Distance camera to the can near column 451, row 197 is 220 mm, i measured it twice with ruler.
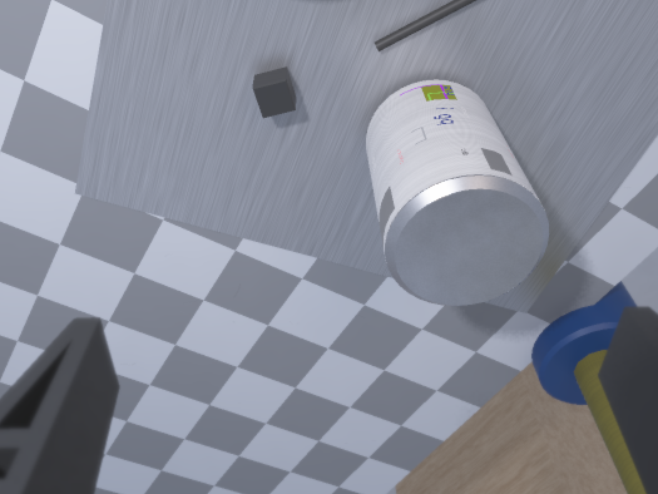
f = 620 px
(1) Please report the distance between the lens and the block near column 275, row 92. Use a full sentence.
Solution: The block near column 275, row 92 is at a depth of 275 mm.
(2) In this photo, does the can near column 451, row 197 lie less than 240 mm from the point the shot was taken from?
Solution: yes
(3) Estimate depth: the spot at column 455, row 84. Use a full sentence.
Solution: Relative to the camera, the spot at column 455, row 84 sits at a depth of 285 mm.
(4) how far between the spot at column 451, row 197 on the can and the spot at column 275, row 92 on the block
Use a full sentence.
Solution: A straight line from the spot at column 451, row 197 on the can to the spot at column 275, row 92 on the block would be 101 mm long.
